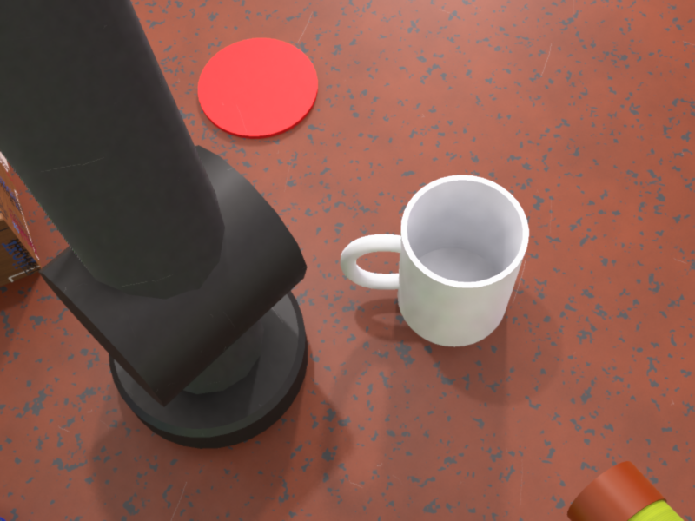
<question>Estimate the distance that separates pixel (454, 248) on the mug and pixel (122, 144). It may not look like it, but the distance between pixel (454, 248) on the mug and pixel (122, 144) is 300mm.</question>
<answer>300mm</answer>
